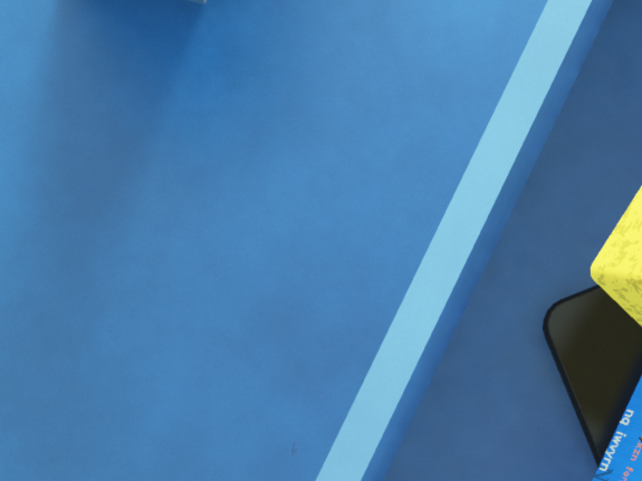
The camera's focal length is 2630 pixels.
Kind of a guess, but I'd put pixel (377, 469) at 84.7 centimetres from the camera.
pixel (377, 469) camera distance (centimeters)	87.2
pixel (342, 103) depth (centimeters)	98.2
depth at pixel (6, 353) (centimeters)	97.3
